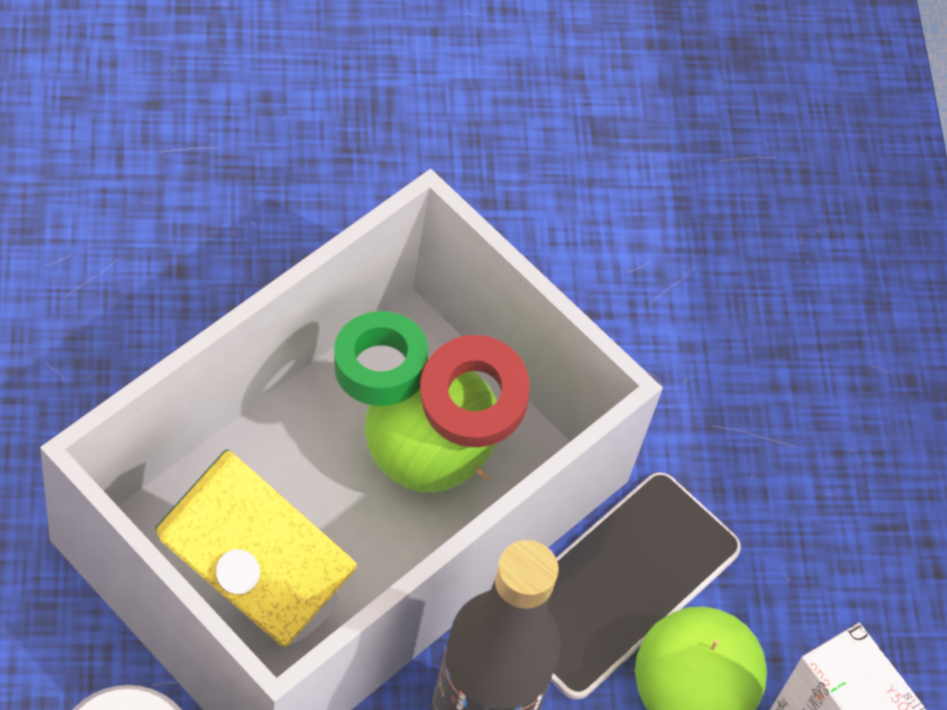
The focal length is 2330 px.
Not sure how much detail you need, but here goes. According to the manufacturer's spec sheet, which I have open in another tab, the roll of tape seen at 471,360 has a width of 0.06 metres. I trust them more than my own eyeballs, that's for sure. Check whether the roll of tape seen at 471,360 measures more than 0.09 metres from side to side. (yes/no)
No
